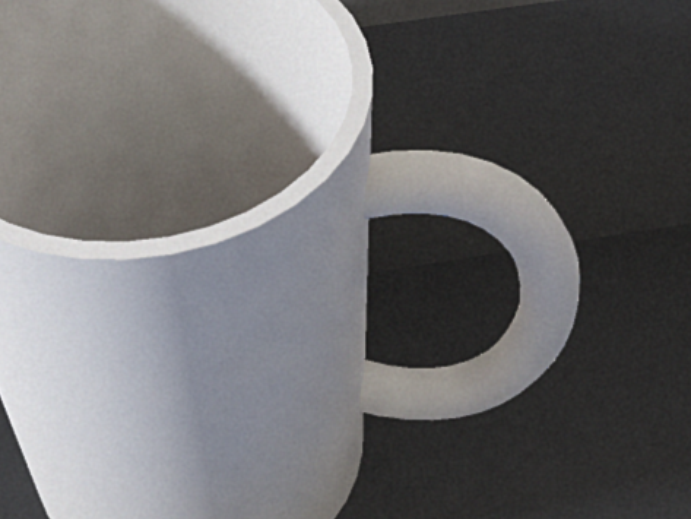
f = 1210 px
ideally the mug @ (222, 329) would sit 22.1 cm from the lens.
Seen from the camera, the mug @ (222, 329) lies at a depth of 17.5 cm.
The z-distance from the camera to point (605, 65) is 25 cm.
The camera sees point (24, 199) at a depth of 22.4 cm.
